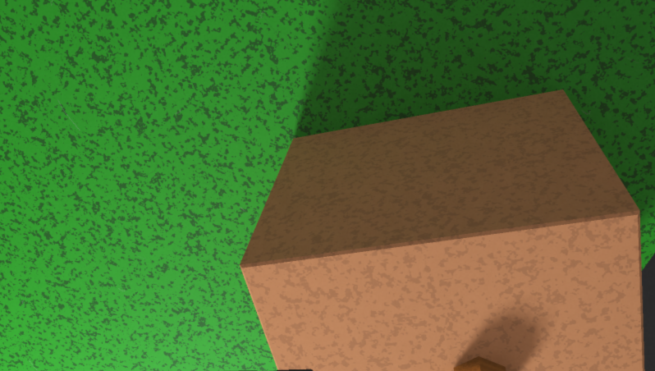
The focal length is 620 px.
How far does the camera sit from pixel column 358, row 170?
23.3 centimeters
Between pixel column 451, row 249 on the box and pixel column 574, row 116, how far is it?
8.6 centimeters
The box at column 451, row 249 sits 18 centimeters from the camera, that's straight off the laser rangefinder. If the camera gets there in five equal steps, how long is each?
3.6 centimeters
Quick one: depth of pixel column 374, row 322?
19.6 centimeters
